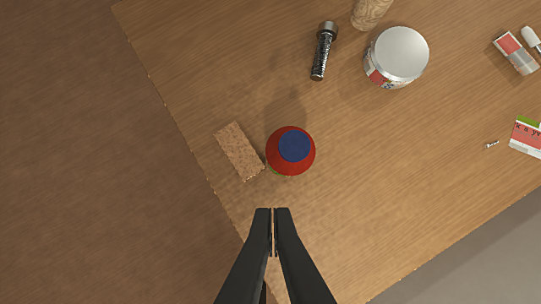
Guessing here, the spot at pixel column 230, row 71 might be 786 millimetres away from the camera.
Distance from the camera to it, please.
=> 349 millimetres
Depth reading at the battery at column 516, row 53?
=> 340 millimetres
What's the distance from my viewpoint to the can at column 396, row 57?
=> 318 millimetres
